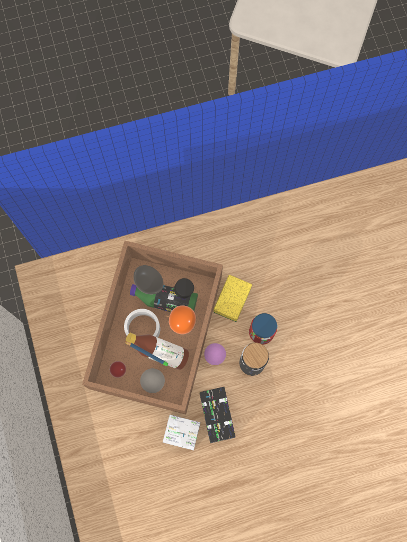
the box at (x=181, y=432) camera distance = 6.3 feet
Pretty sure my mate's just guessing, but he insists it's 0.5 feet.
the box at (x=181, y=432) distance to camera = 6.3 feet
